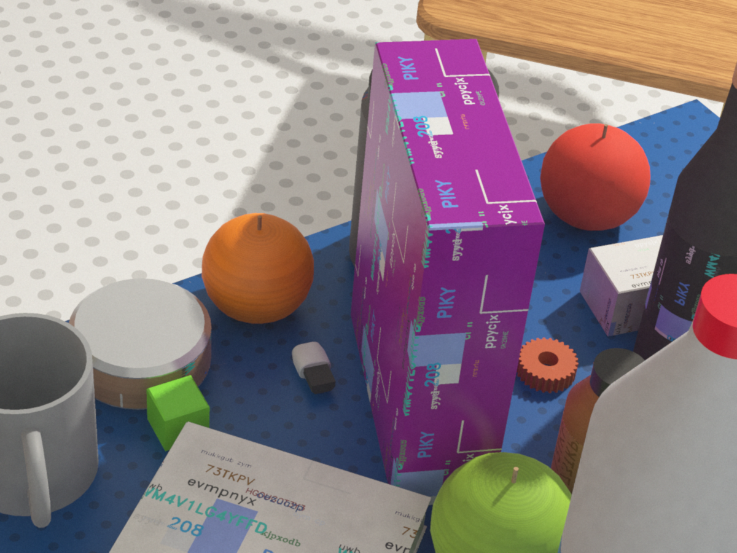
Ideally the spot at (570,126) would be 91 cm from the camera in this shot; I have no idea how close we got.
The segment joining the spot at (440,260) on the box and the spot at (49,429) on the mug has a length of 23.1 cm.
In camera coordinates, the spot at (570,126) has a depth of 254.4 cm.
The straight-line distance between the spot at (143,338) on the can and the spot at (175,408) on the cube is 5.4 cm.
